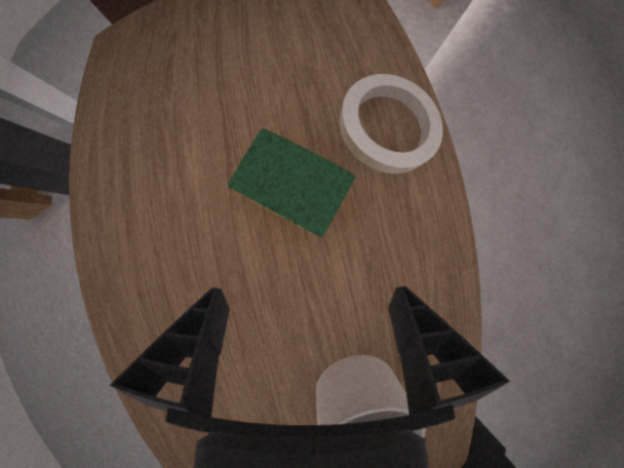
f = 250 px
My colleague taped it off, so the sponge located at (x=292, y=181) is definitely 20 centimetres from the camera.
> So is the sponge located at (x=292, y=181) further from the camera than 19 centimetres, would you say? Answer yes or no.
Yes
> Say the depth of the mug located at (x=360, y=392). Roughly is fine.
In camera coordinates, the mug located at (x=360, y=392) has a depth of 17 centimetres.
